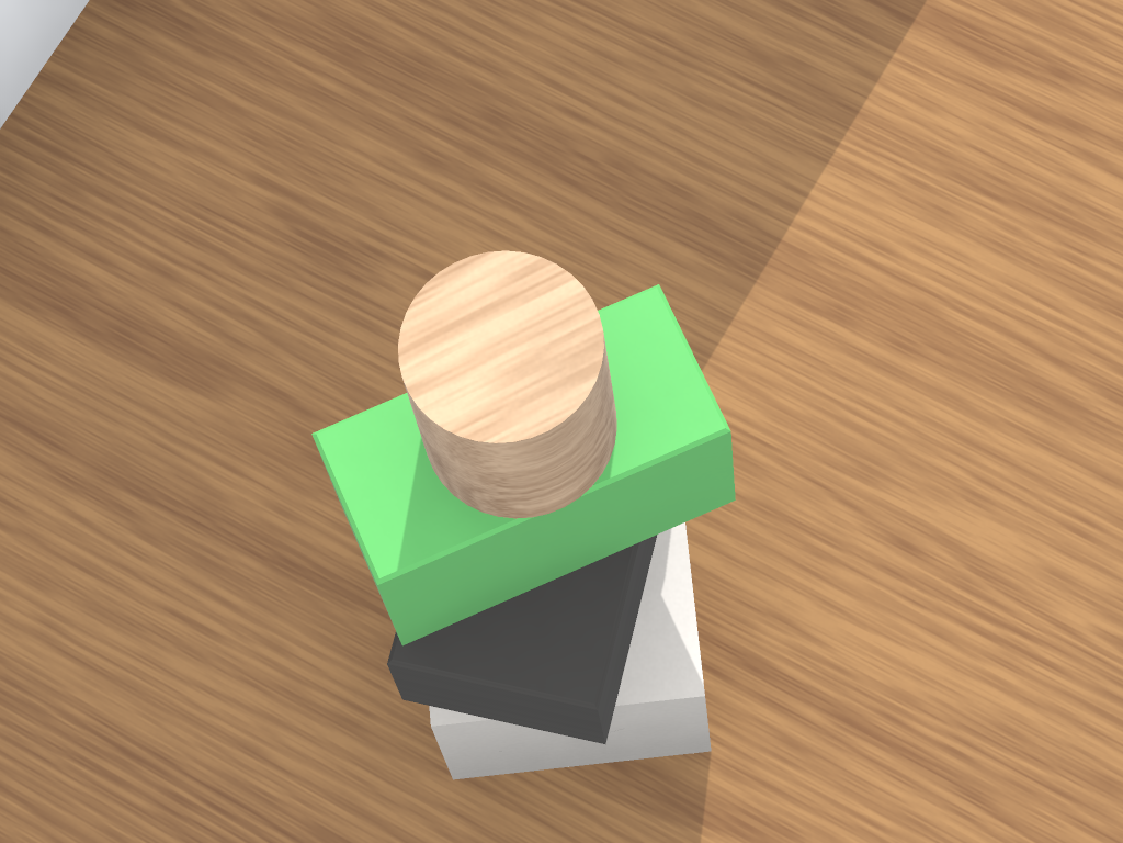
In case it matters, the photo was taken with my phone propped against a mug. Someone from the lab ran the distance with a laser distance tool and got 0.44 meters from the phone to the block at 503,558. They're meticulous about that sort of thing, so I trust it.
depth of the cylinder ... 0.41 meters
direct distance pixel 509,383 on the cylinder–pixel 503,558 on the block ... 0.04 meters
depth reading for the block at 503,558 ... 0.44 meters
